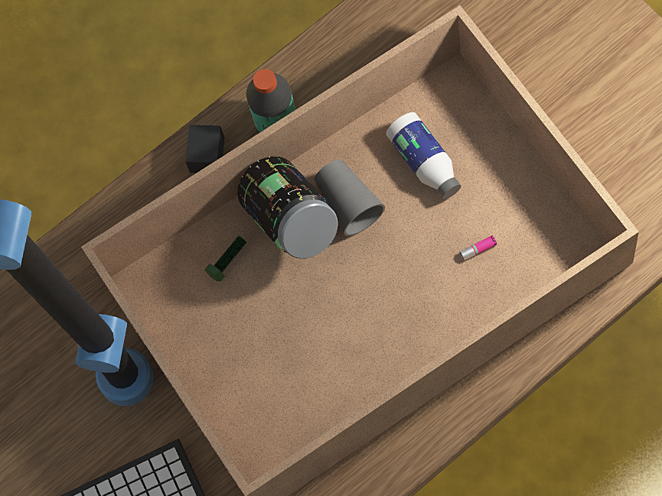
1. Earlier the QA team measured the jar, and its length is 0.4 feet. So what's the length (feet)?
0.4 feet
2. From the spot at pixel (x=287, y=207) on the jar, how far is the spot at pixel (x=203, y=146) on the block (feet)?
about 0.5 feet
